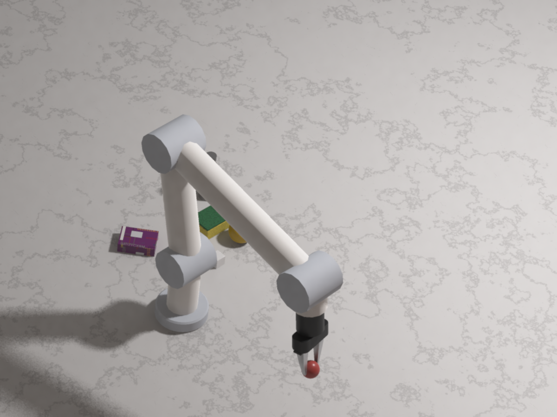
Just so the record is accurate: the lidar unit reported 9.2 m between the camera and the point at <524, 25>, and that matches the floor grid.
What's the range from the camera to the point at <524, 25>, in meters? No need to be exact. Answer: 9.2 m.
